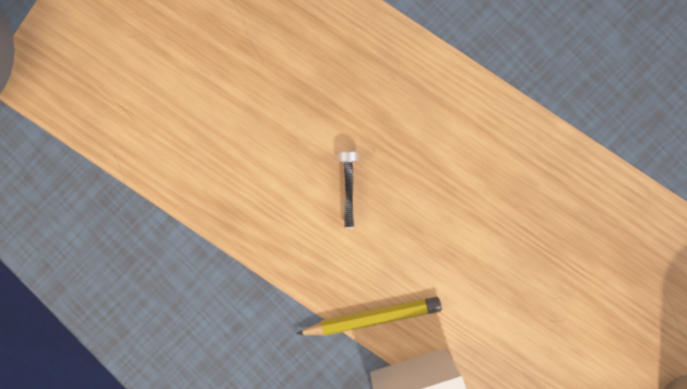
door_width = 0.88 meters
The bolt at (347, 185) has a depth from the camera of 0.39 meters.
